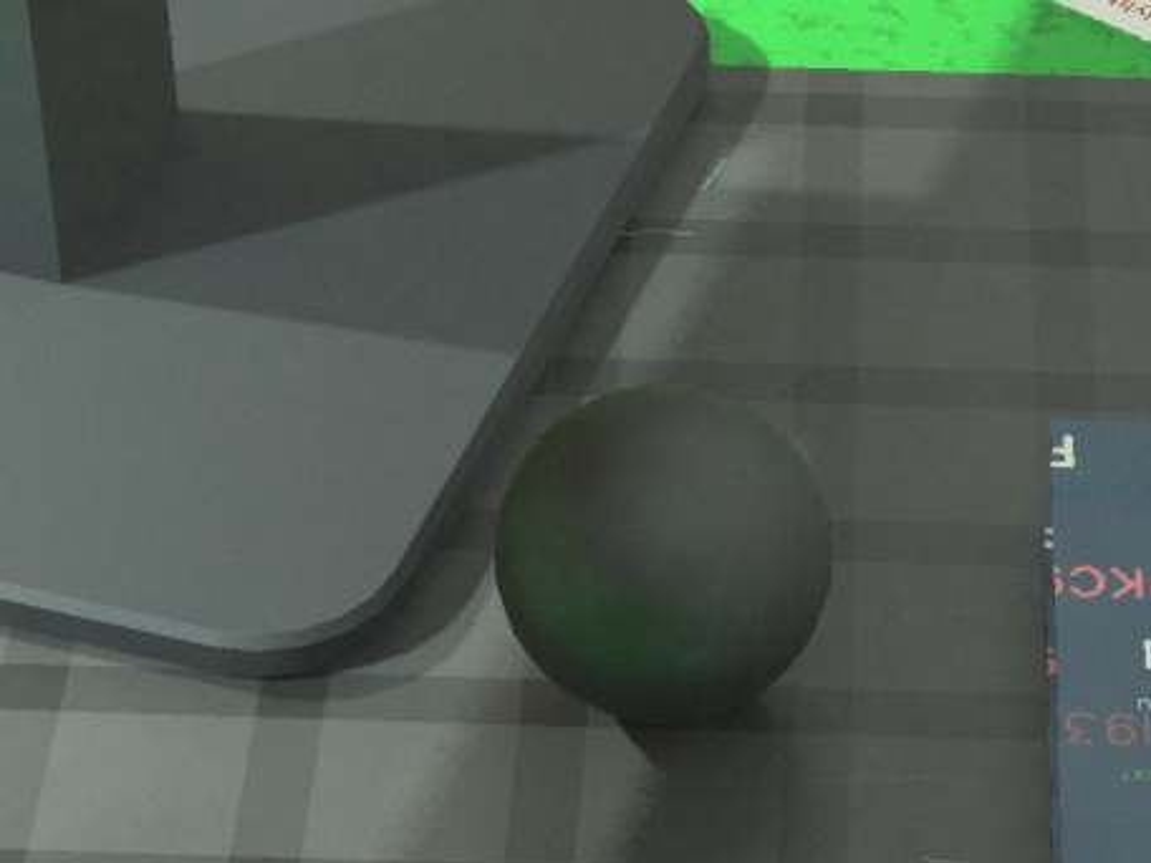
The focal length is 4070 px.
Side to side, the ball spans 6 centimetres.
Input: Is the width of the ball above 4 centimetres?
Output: yes
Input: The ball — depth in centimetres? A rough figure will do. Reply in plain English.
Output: The ball is at a depth of 71 centimetres.
